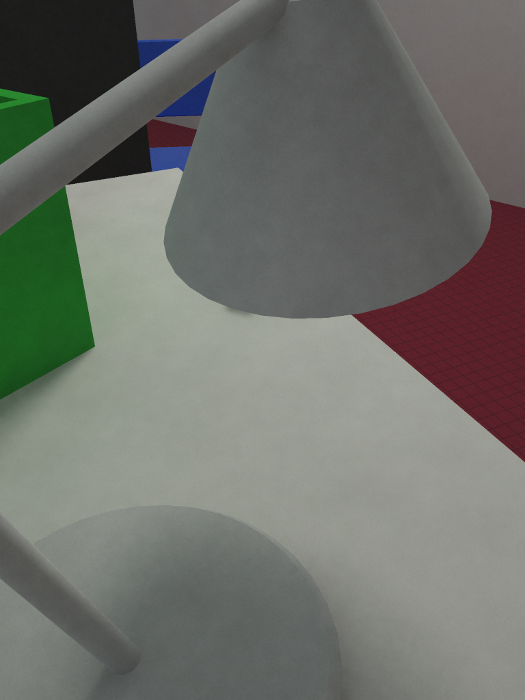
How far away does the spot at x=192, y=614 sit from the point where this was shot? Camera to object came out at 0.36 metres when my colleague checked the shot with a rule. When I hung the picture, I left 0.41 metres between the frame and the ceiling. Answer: 0.36 metres
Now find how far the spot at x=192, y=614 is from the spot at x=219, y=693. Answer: Approximately 0.047 metres
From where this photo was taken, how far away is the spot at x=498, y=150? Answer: Approximately 4.33 metres
